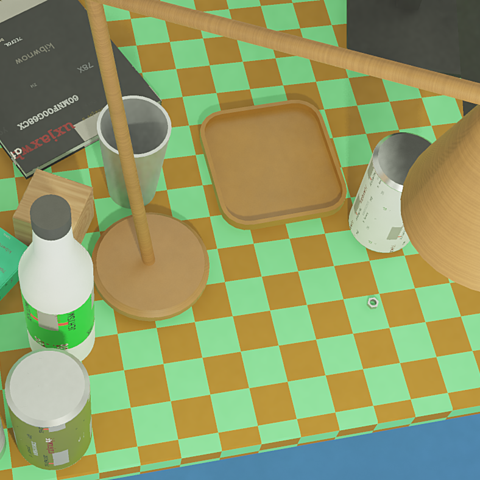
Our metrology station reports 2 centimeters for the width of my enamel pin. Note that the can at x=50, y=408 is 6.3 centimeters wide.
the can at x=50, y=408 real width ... 6.3 centimeters
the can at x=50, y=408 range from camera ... 84.6 centimeters
